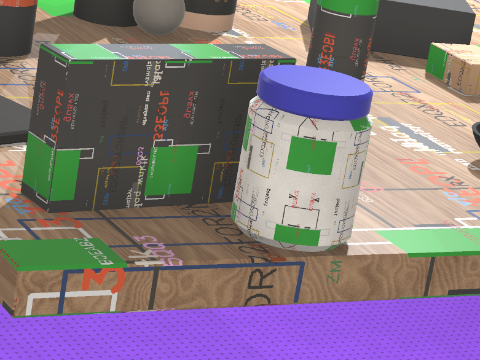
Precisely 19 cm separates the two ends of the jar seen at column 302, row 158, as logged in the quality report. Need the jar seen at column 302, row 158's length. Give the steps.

Actual size = 19.0 cm, as given
There's nothing to calculate: the length is 19.0 cm.
